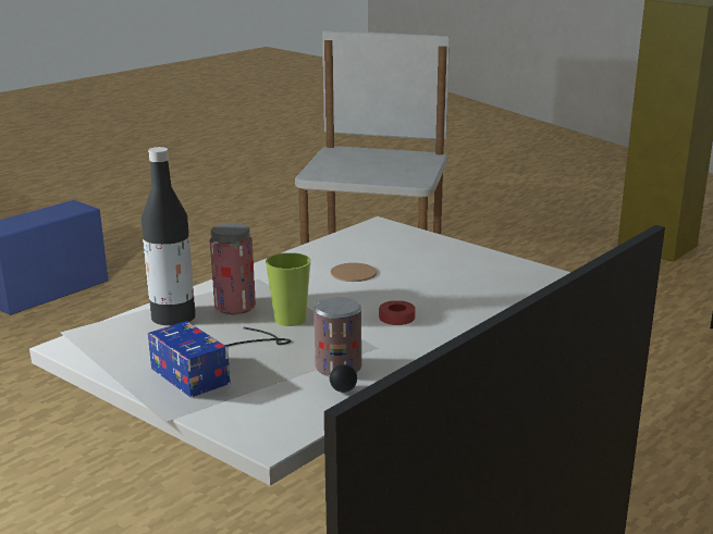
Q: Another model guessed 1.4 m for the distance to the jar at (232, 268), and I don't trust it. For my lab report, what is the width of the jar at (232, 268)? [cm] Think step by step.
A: Depth ≈ 176.5 cm
Edge pixels: (212, 269), (252, 267)
Apparent size = √((252 - 212)² + (269 - 267)²) = 40 px
Focal length ≈ 1010 px
Physical size = depth × apparent size / focal length = 176.5 × 40 / 1010 = 7.0 cm
